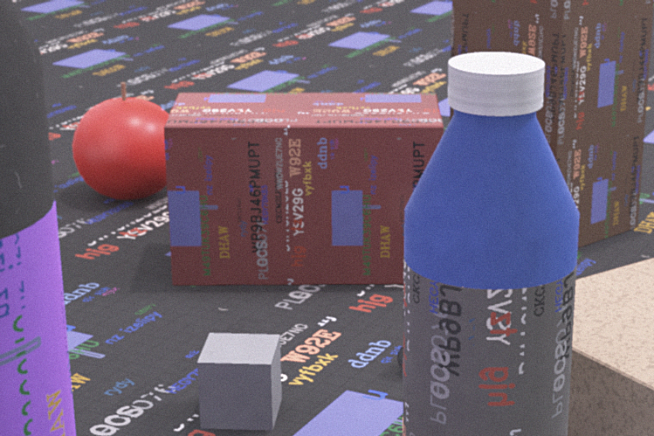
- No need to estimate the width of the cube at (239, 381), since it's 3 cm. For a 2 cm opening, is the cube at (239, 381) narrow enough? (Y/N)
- N
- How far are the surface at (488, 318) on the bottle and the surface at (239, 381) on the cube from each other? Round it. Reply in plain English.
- 13 cm
